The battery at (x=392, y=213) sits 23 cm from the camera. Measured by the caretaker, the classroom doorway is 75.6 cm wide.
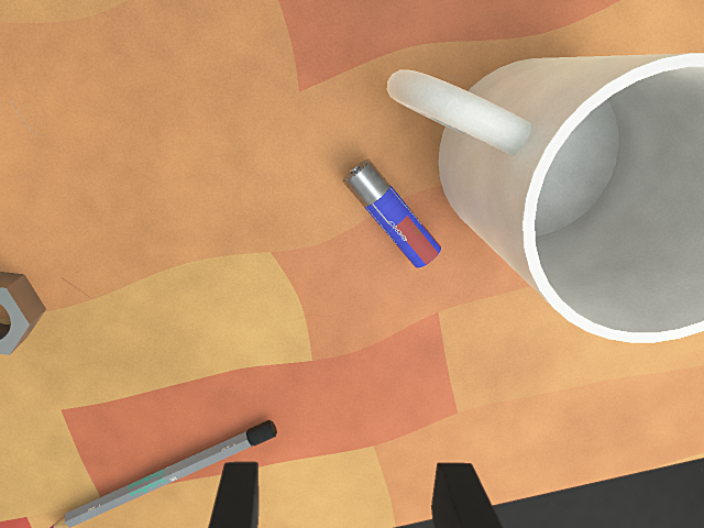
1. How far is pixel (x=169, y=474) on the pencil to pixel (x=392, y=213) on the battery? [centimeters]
Approximately 16.7 cm
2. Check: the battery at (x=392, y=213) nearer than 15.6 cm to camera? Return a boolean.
False
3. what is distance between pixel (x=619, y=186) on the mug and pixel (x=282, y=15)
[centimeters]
Approximately 15 cm
